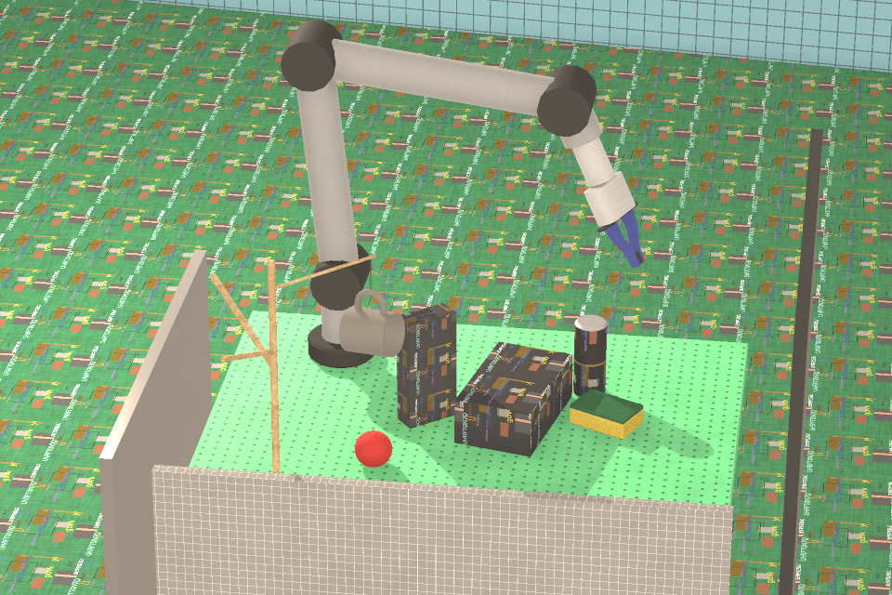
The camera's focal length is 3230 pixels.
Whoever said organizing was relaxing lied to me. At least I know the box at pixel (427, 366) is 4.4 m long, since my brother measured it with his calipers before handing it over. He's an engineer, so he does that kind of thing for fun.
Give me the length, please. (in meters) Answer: That 4.4 m doesn't fit this picture. I'd estimate 0.2 m.
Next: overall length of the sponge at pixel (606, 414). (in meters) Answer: roughly 0.12 m
